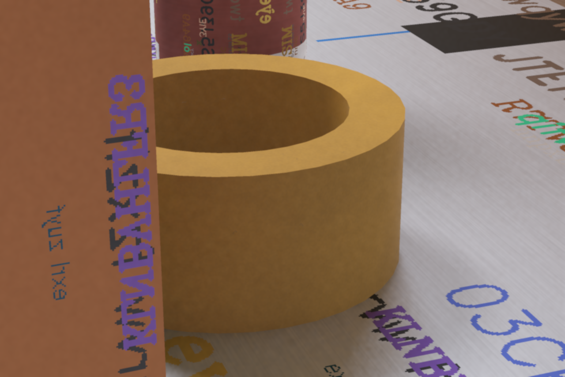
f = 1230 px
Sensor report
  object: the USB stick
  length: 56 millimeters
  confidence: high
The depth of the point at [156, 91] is 407 millimeters.
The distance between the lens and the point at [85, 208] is 236 millimeters.
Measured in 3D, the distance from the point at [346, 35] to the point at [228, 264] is 301 millimeters.
